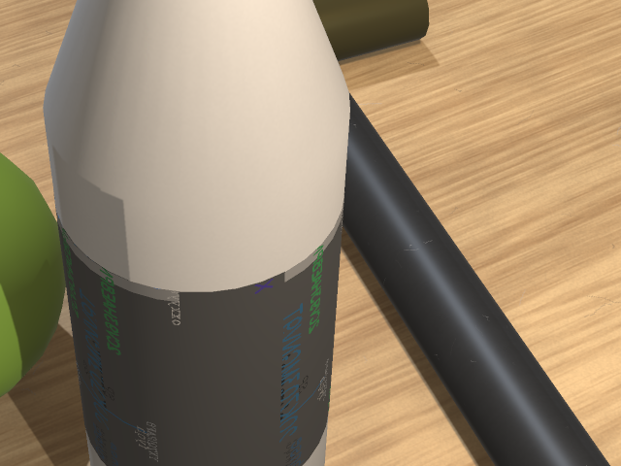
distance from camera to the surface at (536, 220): 45.9 centimetres
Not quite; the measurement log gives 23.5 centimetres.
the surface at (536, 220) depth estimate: 23.5 centimetres
